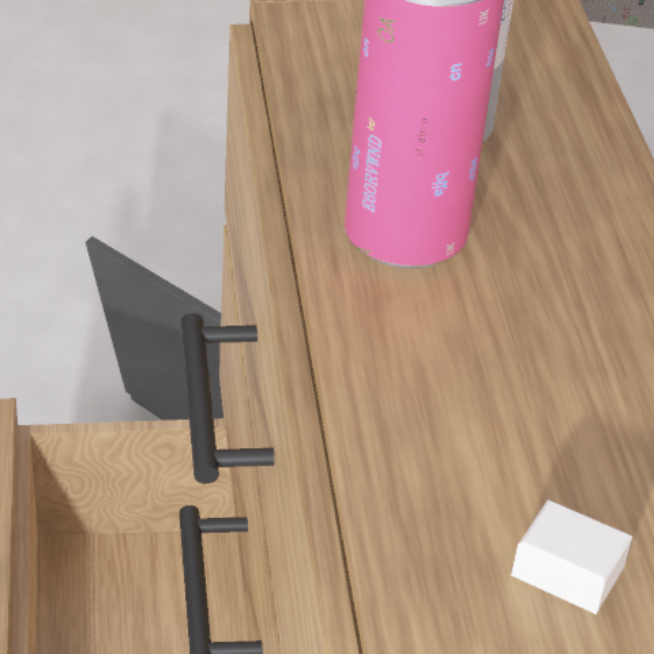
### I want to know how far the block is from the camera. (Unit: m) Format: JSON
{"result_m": 0.556}

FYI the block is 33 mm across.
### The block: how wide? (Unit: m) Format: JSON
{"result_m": 0.033}

